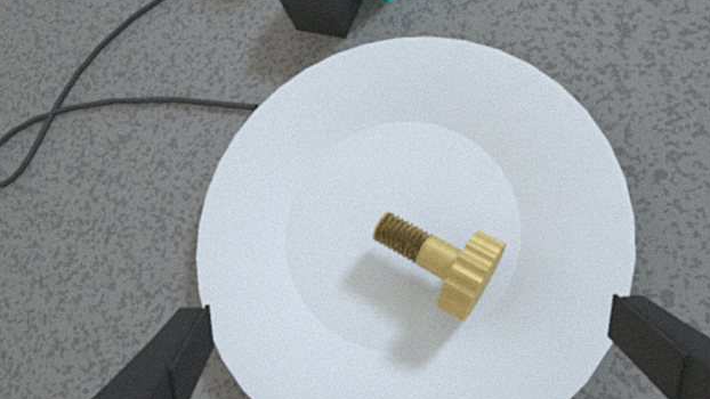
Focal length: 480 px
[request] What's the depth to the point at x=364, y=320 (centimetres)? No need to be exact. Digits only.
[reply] 23
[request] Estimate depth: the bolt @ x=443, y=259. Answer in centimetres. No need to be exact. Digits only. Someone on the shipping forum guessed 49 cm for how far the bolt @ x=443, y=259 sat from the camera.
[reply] 21
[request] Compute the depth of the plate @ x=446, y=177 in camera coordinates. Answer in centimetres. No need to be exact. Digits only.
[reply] 25
